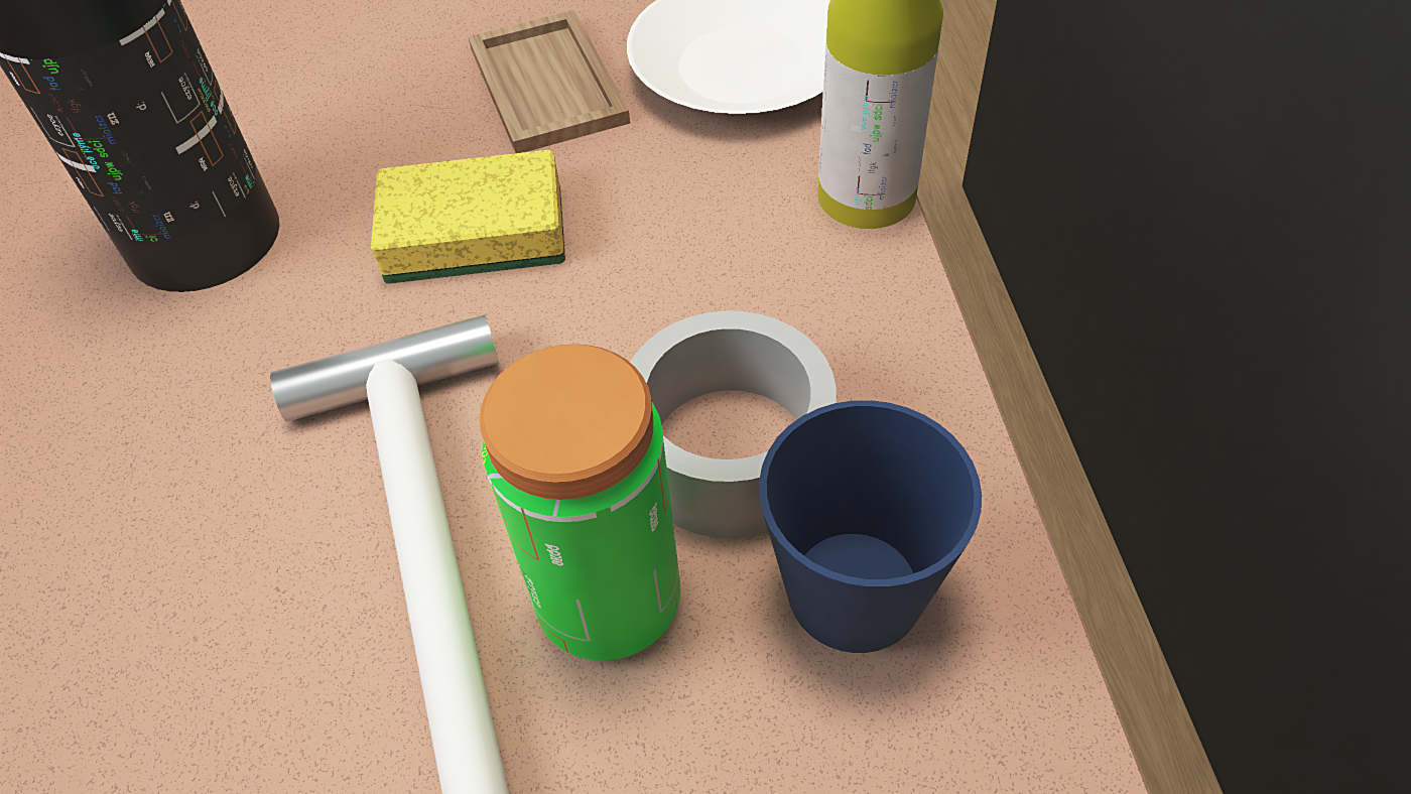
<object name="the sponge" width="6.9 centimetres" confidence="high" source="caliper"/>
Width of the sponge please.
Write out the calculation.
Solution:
Real size = 6.9 cm (as stated)
There's nothing to calculate: the width is 6.9 cm.
